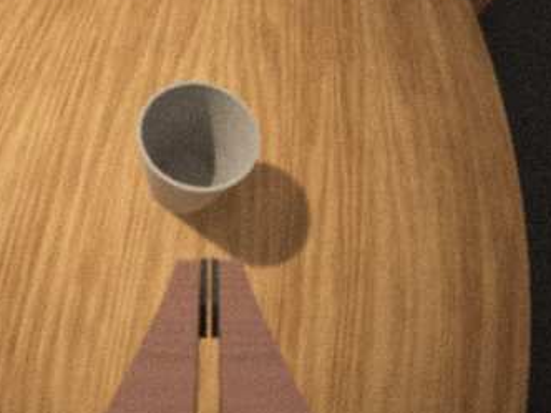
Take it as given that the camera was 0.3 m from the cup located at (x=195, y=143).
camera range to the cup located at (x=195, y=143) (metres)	0.3
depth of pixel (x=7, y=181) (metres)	0.26
